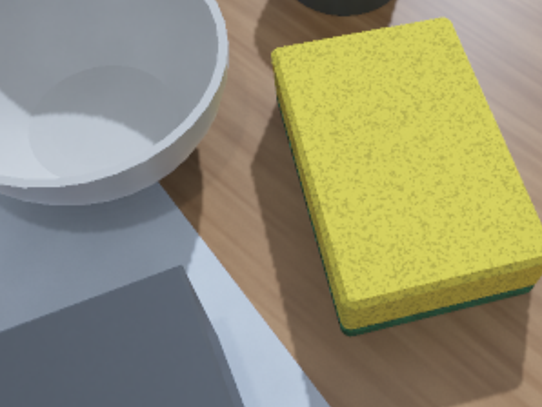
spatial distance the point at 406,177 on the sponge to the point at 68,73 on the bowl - 14.2 cm
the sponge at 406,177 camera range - 20.4 cm
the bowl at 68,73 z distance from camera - 26.7 cm
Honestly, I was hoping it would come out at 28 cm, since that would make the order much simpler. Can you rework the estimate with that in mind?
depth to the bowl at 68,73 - 26.7 cm
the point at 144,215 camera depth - 23.6 cm
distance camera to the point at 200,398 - 14.3 cm
